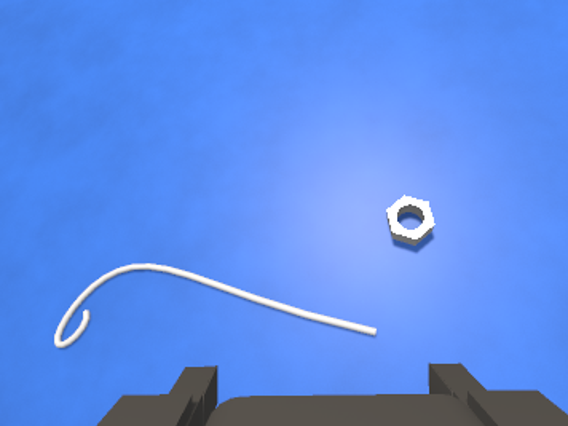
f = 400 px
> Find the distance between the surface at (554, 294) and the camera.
Approx. 225 mm.
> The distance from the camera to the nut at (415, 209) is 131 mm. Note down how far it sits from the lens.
131 mm.
